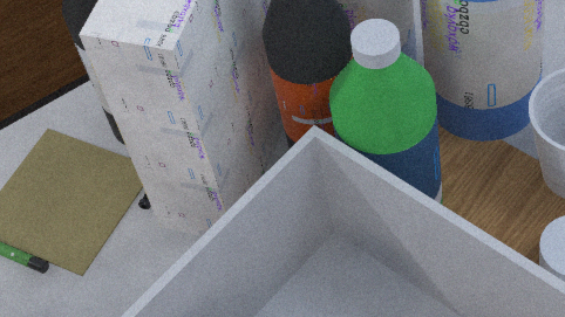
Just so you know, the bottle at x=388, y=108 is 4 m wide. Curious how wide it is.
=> 4 m can't be right. It looks like about 0.068 m.
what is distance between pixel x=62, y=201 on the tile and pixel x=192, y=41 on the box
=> 0.247 m
